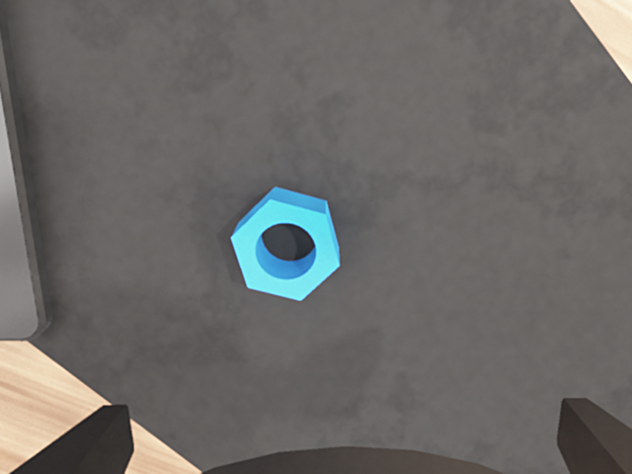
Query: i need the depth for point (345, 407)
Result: 225 millimeters
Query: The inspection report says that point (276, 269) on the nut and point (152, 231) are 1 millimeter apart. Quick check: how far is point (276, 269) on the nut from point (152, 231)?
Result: I think there's been a mix-up: it looks like 47 millimeters, not 1 millimeter.
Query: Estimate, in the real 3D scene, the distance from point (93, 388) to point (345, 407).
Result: 100 millimeters
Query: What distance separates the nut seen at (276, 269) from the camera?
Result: 195 millimeters
